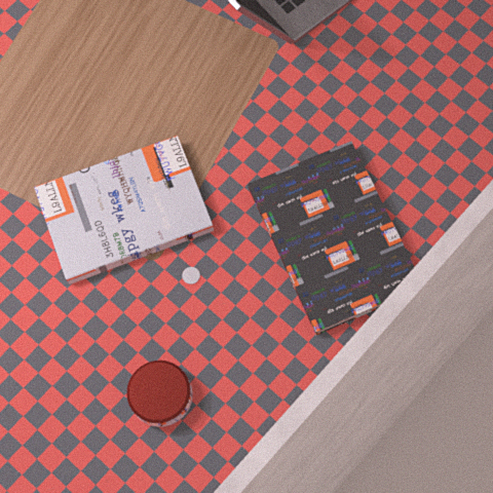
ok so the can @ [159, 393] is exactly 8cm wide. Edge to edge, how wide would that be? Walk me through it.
Actual span = 8.0 cm (your figure)
There's nothing to calculate: the width is 8.0 cm.
